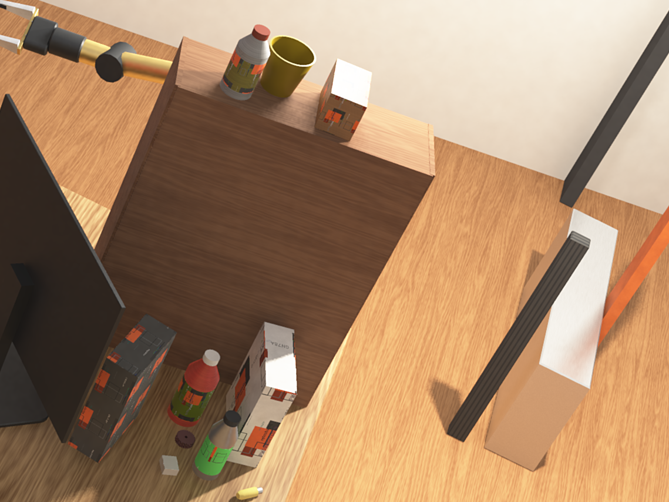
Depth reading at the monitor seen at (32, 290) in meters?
3.05
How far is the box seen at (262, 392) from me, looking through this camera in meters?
3.2
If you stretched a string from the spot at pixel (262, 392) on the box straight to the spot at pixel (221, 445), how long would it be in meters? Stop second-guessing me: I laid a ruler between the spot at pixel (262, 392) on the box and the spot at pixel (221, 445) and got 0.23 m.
0.23
